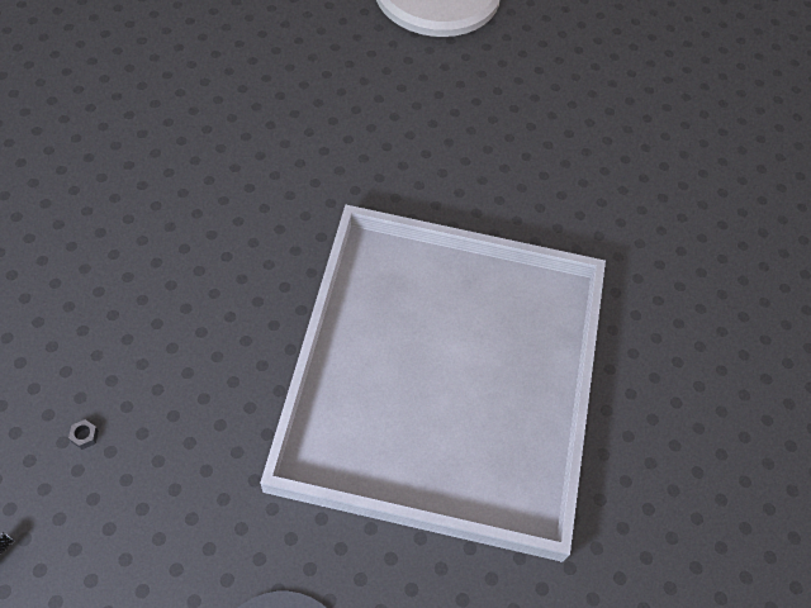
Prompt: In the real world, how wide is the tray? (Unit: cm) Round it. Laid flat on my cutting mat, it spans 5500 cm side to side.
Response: I think there's been a mix-up: it looks like 20 cm, not 5500 cm.

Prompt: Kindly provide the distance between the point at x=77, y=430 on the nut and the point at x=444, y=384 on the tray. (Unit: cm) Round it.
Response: 25 cm.

